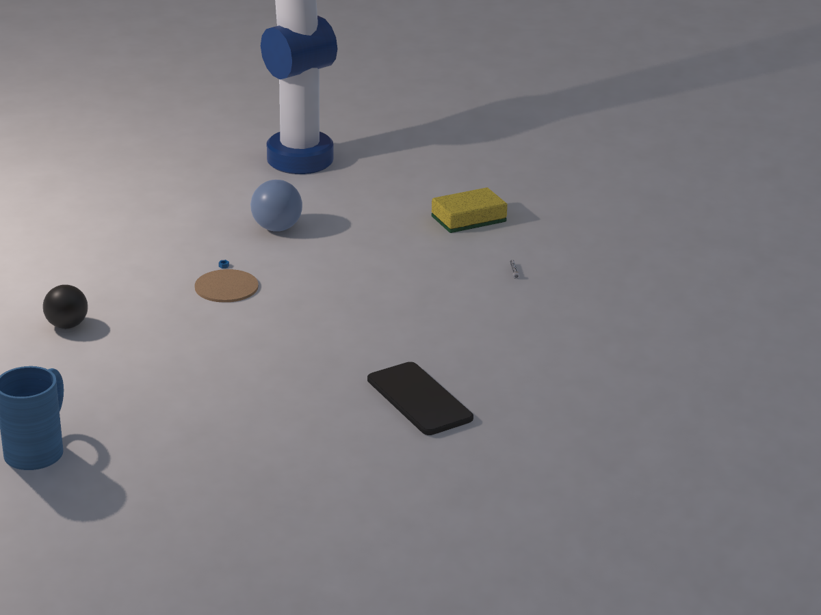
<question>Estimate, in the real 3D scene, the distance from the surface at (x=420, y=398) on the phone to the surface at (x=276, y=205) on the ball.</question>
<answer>0.47 meters</answer>
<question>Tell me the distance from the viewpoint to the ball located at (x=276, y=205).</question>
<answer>2.26 meters</answer>
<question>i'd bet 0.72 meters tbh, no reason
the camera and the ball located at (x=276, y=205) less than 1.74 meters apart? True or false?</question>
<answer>false</answer>
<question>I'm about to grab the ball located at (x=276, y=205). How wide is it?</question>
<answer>0.07 meters</answer>
